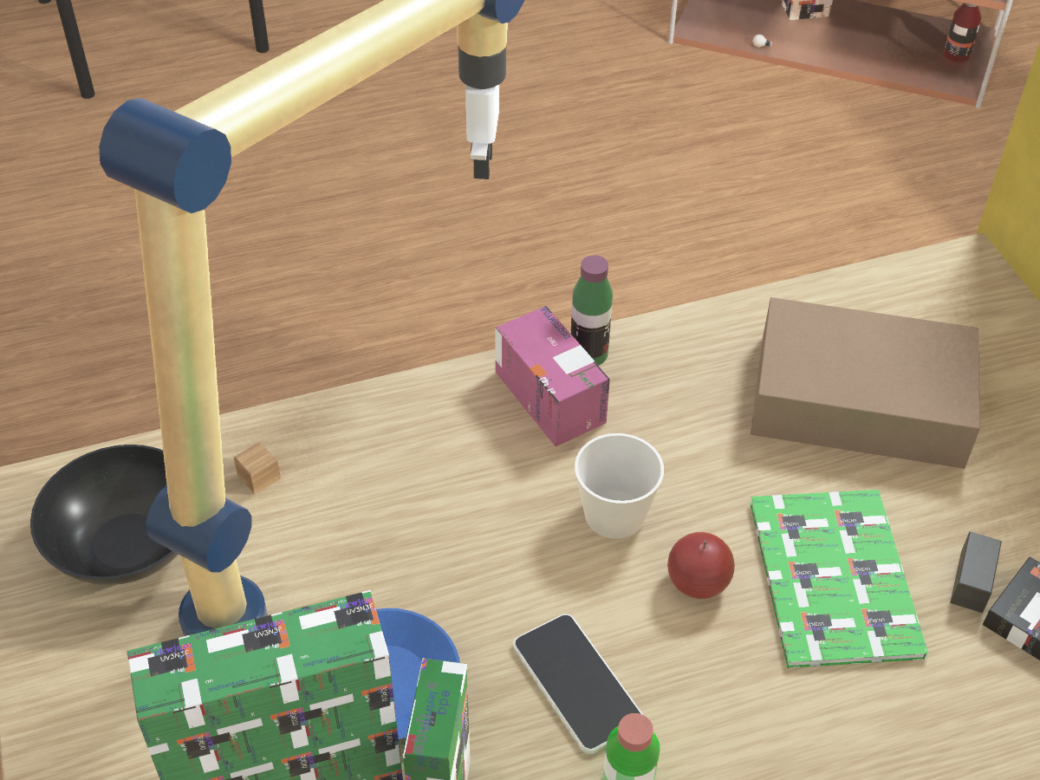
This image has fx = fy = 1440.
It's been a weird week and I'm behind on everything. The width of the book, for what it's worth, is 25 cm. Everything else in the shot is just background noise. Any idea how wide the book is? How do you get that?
Actual span = 25.0 cm (your figure)
There's nothing to calculate: the width is 25.0 cm.
